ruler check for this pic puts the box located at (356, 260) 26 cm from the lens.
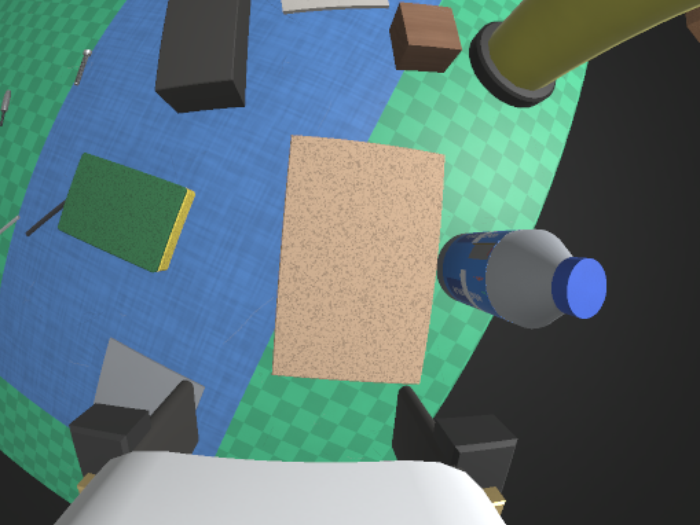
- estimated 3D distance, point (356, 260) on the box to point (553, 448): 143.8 cm
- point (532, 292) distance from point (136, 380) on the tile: 31.6 cm
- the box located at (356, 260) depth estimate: 26 cm
